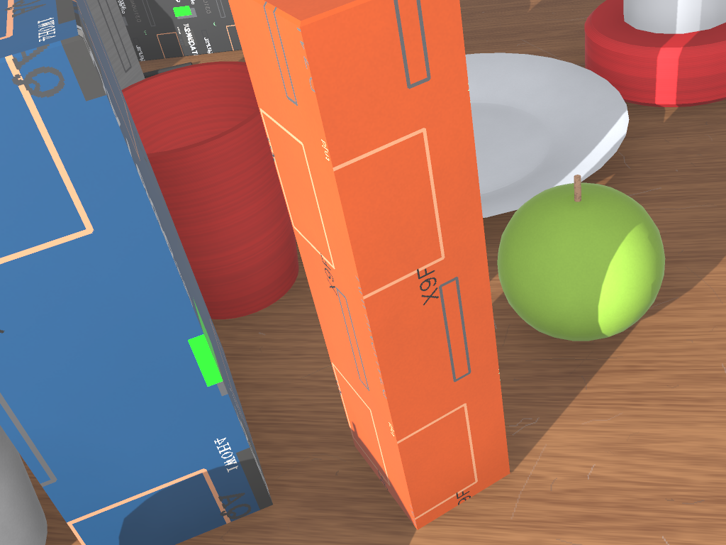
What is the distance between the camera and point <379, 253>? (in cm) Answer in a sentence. Seen from the camera, point <379, 253> lies at a depth of 19.8 cm.
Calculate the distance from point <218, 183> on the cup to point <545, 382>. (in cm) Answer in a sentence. From point <218, 183> on the cup to point <545, 382> it is 14.8 cm.
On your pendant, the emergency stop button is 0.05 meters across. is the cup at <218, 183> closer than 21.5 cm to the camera No
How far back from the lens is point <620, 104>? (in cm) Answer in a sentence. The camera is separated from point <620, 104> by 42.3 cm.
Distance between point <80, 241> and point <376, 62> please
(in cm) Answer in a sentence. The Euclidean distance from point <80, 241> to point <376, 62> measures 8.9 cm.
